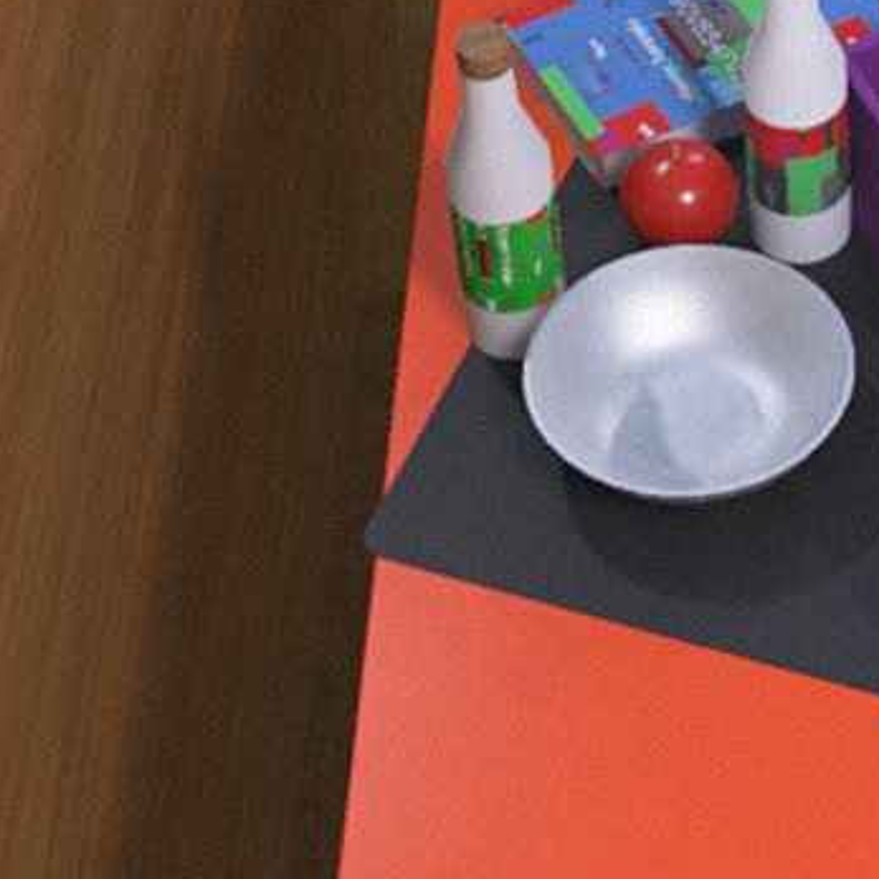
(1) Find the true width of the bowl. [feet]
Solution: roughly 0.6 feet
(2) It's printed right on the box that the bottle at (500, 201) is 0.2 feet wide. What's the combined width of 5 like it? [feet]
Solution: 1 foot
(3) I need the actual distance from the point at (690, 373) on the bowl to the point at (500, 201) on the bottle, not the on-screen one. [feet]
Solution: roughly 0.6 feet
